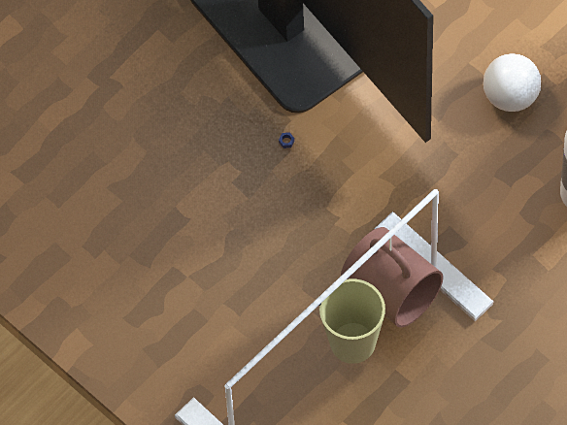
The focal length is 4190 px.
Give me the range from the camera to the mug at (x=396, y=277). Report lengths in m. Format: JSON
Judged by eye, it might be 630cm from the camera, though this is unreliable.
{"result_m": 4.64}

